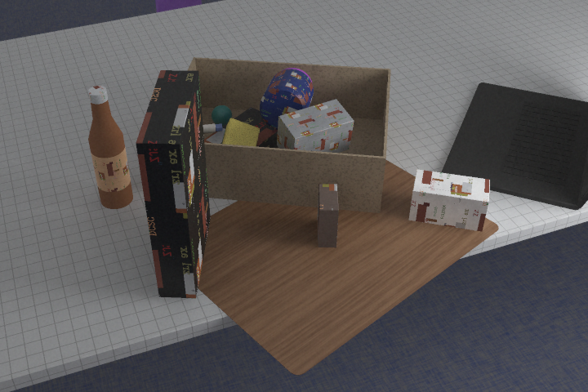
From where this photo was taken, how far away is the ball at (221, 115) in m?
approx. 1.51 metres
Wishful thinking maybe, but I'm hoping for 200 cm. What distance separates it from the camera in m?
approx. 1.51 metres
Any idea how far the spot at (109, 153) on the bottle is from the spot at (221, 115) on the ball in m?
approx. 0.32 metres
